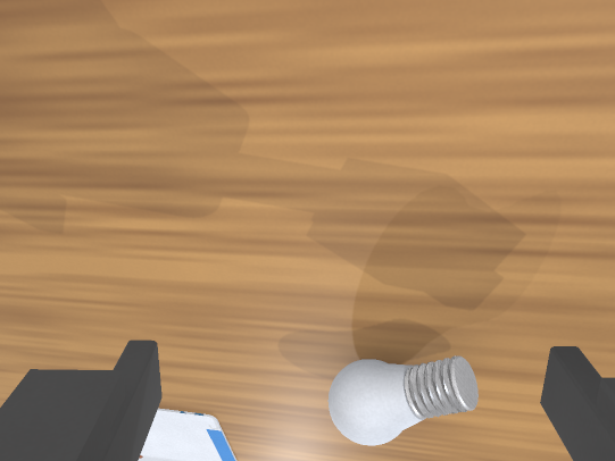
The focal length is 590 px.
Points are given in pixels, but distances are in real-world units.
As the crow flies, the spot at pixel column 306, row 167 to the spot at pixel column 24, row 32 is 6.3 cm.
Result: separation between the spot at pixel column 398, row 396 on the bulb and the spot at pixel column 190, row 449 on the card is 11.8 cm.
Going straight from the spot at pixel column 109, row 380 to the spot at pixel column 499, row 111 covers 8.4 cm.
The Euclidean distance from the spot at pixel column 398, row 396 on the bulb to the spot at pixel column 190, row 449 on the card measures 11.8 cm.
